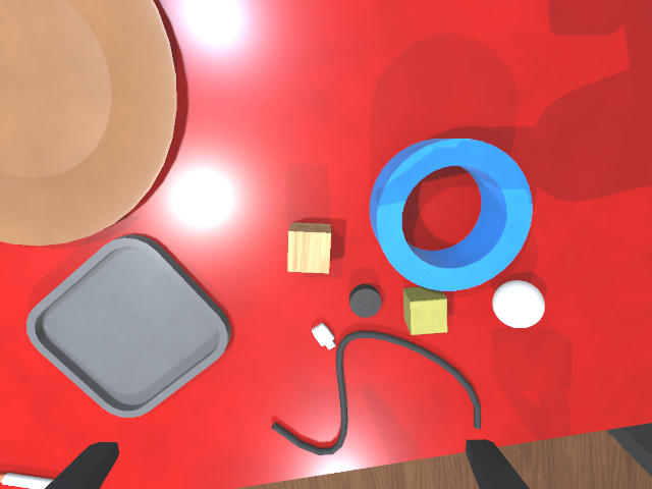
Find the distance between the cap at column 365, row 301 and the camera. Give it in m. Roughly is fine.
0.34

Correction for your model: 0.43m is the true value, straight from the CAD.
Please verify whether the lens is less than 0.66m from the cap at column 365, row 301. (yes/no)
Yes.

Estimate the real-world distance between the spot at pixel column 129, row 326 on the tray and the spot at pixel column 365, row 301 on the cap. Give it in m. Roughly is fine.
0.27

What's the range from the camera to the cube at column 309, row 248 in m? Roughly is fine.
0.39

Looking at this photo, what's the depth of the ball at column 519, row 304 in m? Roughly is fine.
0.4

